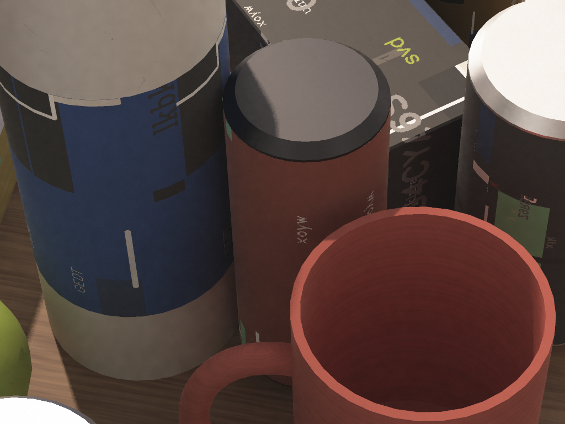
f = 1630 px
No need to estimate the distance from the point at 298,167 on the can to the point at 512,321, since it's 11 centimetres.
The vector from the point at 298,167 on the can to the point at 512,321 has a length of 11 centimetres.
